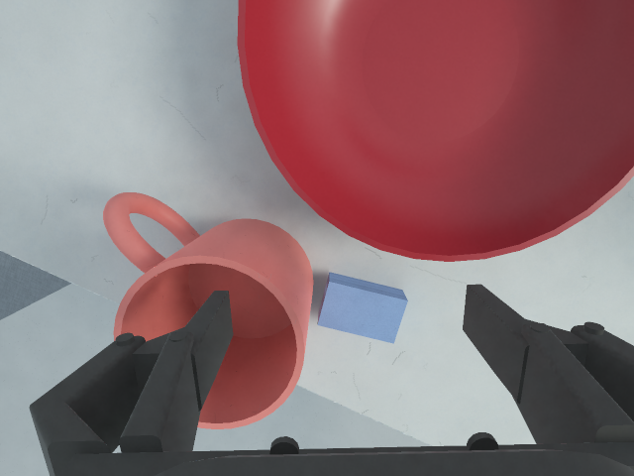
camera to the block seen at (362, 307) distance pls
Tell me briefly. 20.3 centimetres from the camera.
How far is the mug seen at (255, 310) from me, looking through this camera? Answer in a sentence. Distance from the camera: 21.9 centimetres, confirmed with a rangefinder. That's 21.9 centimetres.
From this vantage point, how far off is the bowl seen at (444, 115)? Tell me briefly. Depth: 18.9 centimetres.
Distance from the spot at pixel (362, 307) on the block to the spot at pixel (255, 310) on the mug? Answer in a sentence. It comes to 6.5 centimetres.
